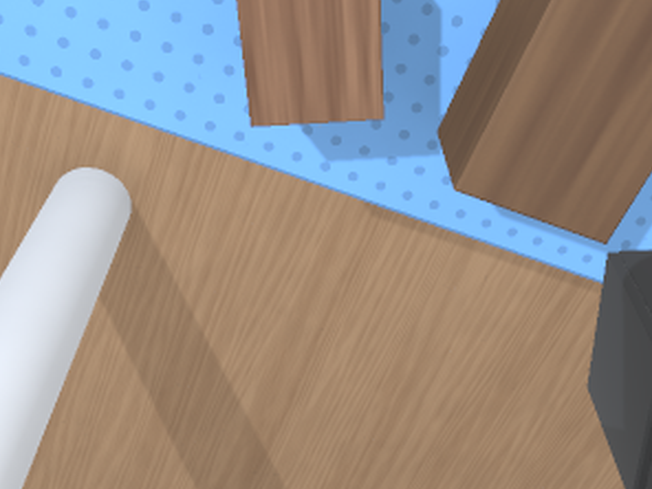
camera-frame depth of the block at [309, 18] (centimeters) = 22
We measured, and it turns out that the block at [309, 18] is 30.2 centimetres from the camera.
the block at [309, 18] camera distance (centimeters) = 30.2
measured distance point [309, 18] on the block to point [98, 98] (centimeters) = 11.8
